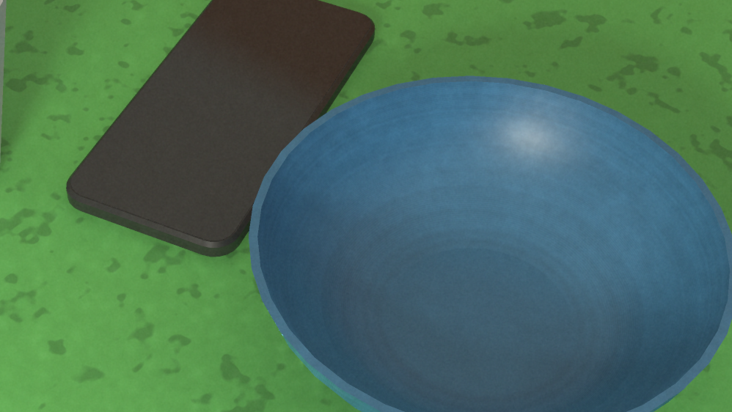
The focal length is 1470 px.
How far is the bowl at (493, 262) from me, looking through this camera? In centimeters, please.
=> 54.1
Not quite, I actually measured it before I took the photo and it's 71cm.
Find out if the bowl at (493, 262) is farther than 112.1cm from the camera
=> nope
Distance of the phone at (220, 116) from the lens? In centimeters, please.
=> 76.4
